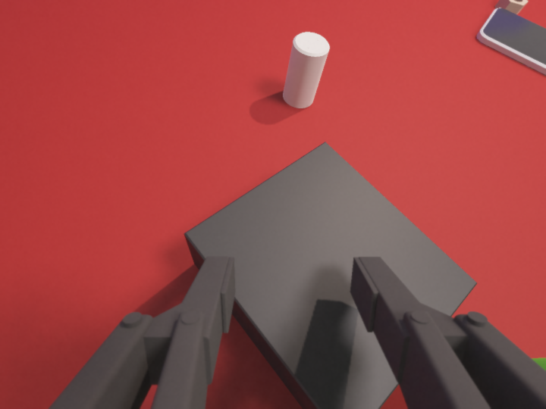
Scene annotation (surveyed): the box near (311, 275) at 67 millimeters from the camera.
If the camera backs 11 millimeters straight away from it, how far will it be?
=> It works out to 78 millimeters.
